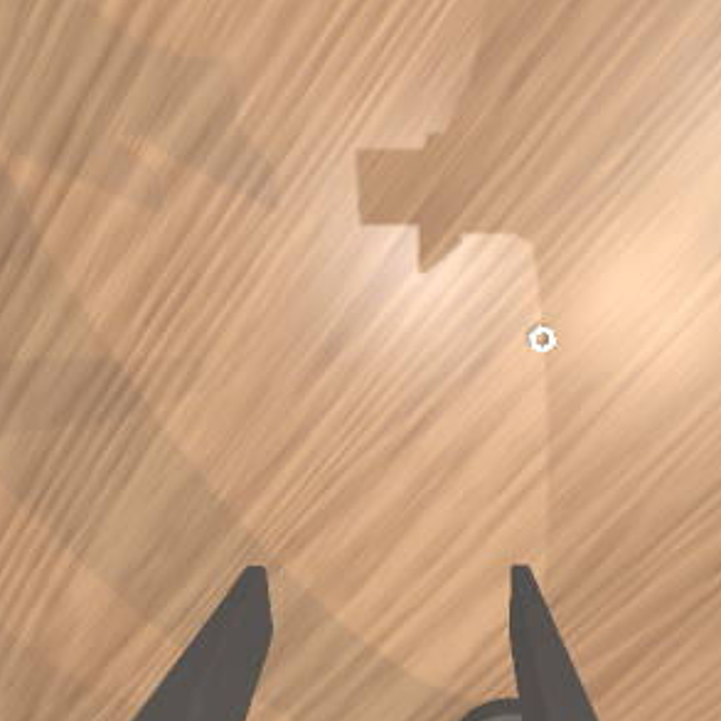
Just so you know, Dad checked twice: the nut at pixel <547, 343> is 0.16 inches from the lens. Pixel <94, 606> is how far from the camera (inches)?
19.2 inches.
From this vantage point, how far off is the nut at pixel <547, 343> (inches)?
I think there's been a mix-up: it looks like 15.5 inches, not 0.16 inches.
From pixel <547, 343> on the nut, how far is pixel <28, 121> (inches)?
11.7 inches.
